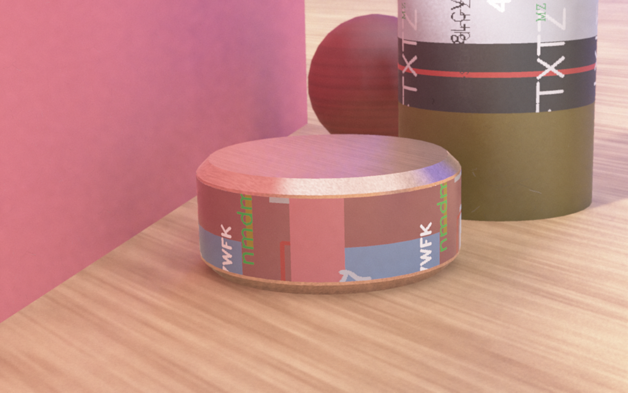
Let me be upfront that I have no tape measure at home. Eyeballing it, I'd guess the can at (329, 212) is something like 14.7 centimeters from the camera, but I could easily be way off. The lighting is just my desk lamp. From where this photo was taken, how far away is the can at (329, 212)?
32.7 centimeters

